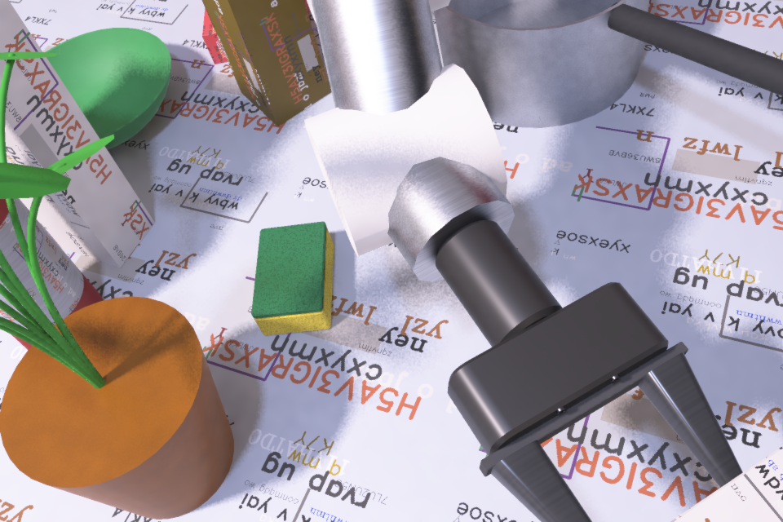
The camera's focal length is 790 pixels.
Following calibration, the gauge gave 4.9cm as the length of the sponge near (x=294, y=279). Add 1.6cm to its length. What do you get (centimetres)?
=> 6.5cm
